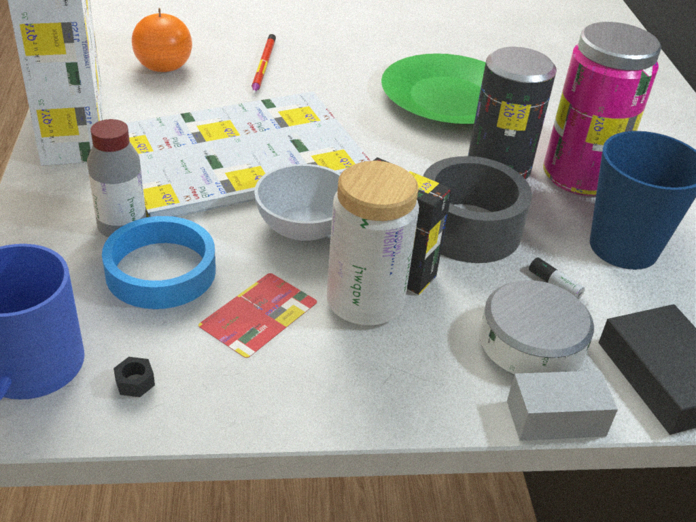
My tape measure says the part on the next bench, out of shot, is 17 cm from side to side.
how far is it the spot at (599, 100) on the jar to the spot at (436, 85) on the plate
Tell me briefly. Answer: Approximately 25.6 cm.
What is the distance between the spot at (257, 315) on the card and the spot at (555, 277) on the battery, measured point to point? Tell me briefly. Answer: Close to 25.6 cm.
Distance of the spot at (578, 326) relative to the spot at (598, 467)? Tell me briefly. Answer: Around 10.6 cm.
